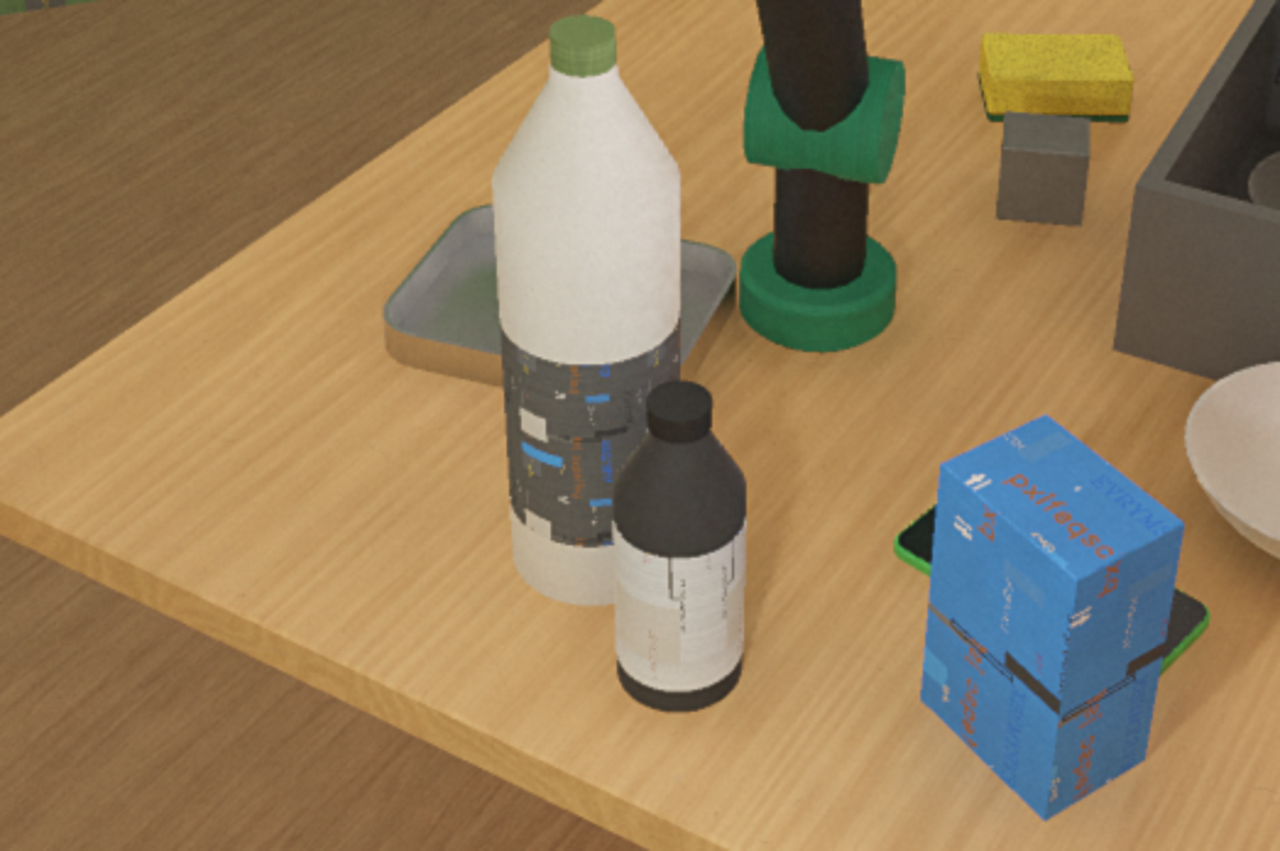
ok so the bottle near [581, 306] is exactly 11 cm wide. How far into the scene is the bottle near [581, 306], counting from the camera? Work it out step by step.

True size = 11.0 cm, as given
Edge pixels: (500, 310), (679, 310)
Size in pixels = 679 − 500 = 179 px
Focal length ≈ 2090 px
Depth = focal length × true size ÷ size in pixels = 2090 × 11.0 ÷ 179 = 128.4 cm
